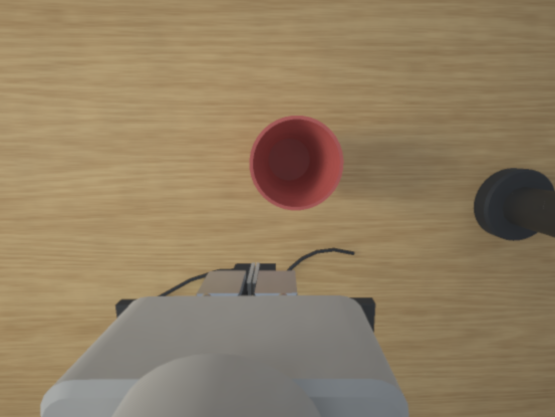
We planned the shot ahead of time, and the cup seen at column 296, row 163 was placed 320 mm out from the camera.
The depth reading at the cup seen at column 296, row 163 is 320 mm.
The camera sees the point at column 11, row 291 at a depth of 353 mm.
